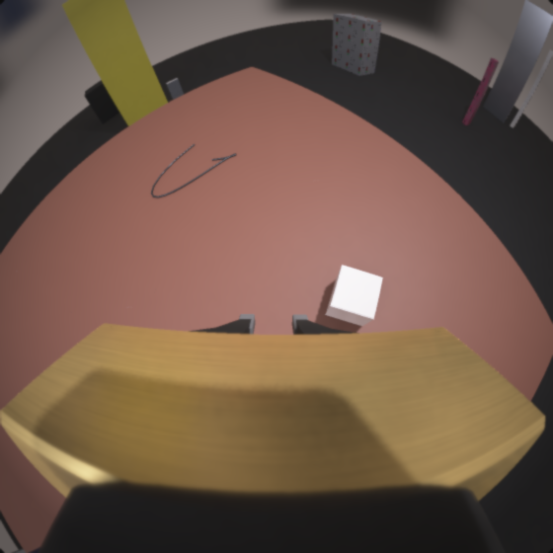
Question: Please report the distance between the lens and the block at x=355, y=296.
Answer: Approximately 251 millimetres

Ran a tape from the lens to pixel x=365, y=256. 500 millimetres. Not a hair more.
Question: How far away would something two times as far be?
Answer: 1000 millimetres

